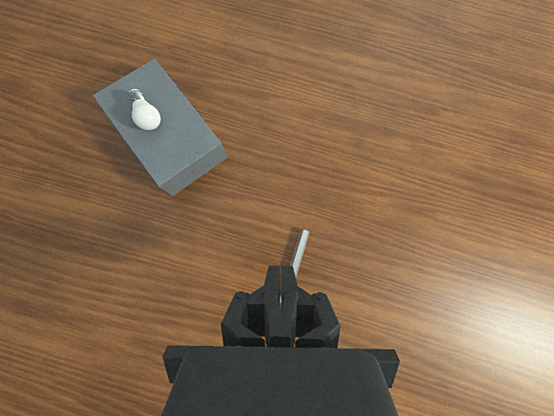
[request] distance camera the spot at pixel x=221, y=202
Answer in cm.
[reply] About 24.7 centimetres
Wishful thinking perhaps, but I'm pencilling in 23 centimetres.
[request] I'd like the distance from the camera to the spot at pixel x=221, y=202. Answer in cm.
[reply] About 24.7 centimetres
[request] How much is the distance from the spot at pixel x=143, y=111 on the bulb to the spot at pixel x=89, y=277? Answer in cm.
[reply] About 16.5 centimetres
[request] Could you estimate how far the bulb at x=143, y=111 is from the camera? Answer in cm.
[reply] About 20.1 centimetres
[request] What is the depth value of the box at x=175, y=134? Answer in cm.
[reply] About 22.1 centimetres
